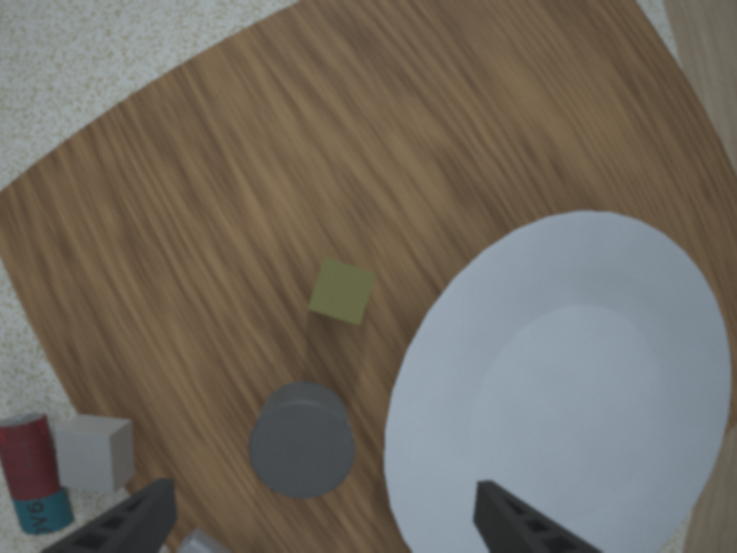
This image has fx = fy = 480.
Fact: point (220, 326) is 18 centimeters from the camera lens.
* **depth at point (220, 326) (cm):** 18
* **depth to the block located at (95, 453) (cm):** 15
